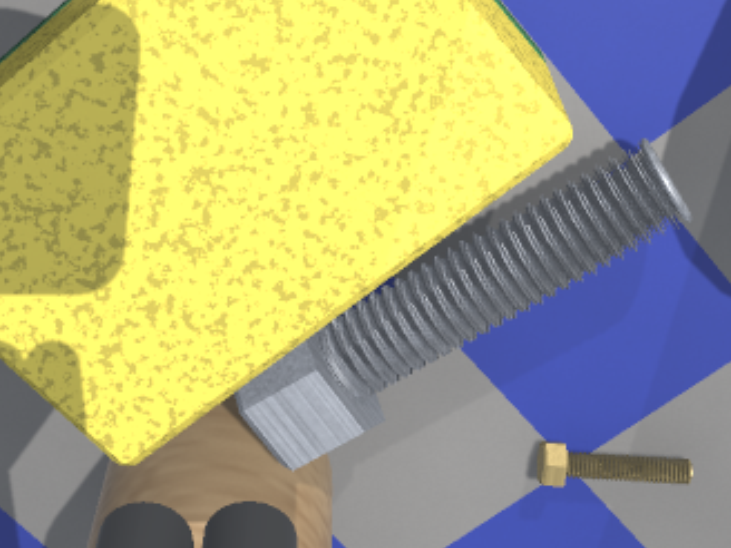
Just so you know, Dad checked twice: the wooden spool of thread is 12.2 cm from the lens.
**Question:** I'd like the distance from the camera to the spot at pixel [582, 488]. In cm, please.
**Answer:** Around 26.8 cm.

